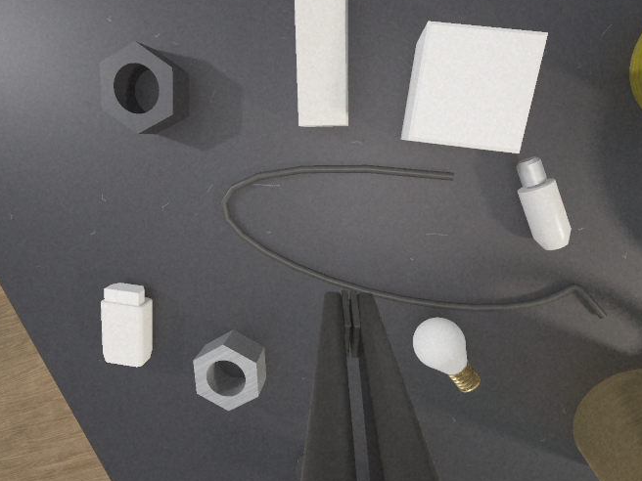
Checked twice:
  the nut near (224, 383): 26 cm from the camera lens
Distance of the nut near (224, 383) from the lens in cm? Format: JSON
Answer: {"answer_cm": 26}
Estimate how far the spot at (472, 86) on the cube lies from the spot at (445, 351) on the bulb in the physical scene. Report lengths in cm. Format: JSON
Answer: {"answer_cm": 12.9}
